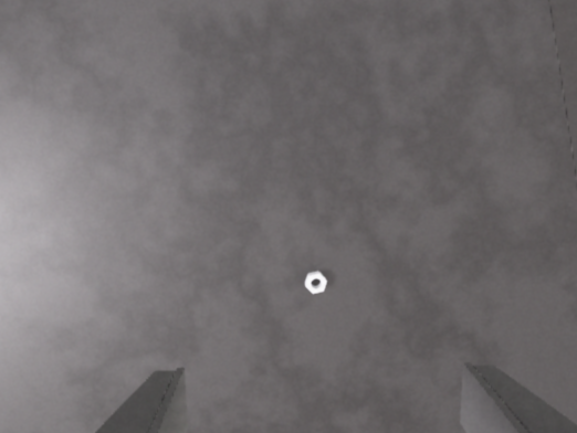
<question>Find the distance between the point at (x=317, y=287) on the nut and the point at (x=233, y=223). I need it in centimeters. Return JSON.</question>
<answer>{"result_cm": 7.5}</answer>
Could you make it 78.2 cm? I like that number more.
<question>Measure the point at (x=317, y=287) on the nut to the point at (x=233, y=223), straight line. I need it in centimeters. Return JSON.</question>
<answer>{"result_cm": 7.5}</answer>
